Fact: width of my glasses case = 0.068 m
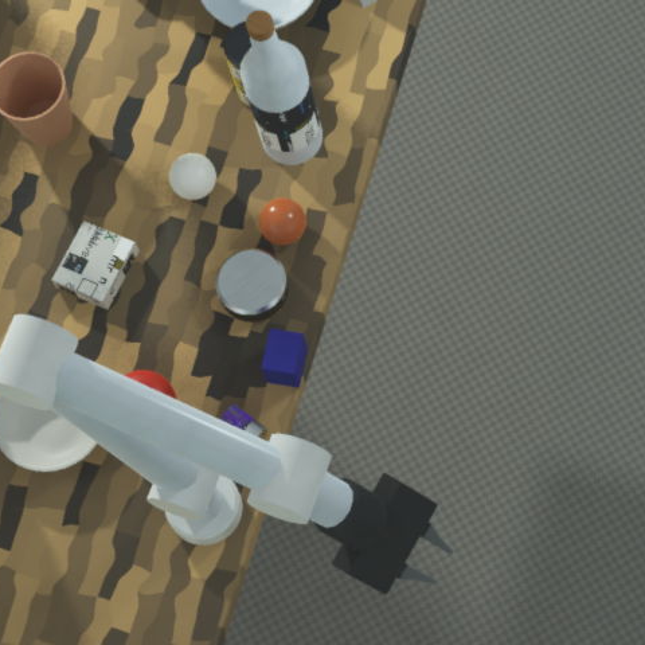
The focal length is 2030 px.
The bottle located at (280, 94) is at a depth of 2.3 m.
